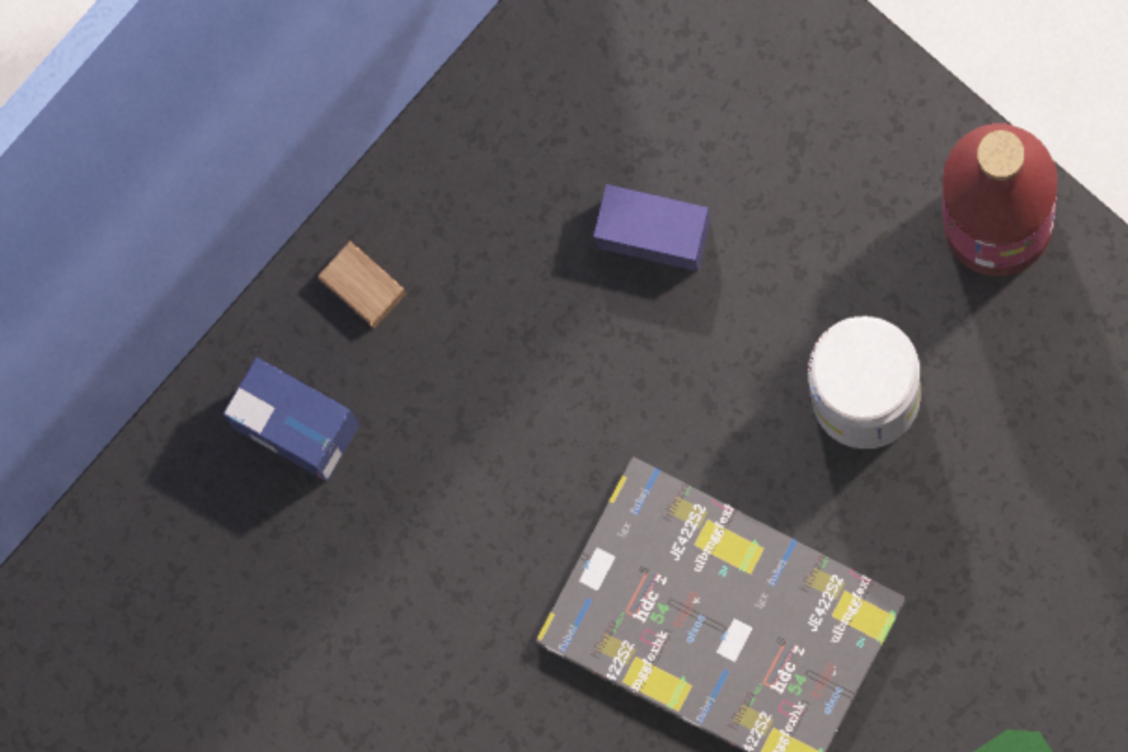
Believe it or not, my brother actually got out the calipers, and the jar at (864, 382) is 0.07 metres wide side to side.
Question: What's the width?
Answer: The answer is 0.07 metres.

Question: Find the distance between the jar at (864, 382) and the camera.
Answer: 4.89 metres.

